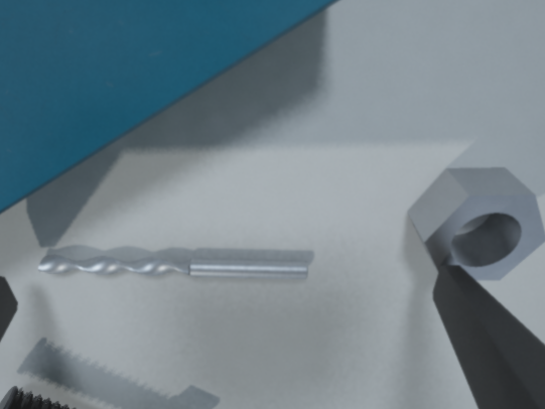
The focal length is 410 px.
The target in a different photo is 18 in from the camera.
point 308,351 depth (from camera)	6 in
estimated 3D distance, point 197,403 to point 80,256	3 in
